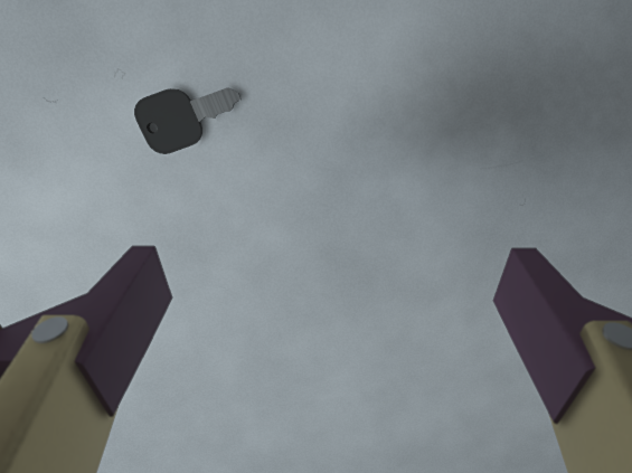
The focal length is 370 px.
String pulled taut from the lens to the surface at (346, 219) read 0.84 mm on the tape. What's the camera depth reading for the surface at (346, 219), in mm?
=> That 0.84 mm doesn't fit this picture. I'd estimate 162 mm.
